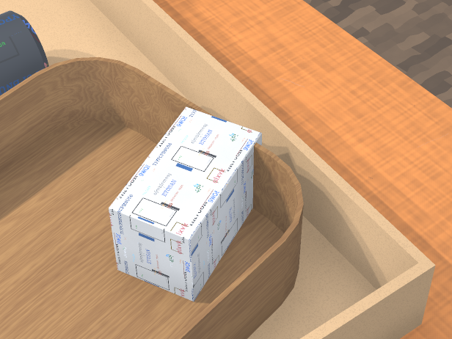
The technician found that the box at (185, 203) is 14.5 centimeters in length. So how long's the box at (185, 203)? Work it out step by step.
Physical span ≈ 14.5 cm (your figure)
There's nothing to calculate: the length is 14.5 cm.
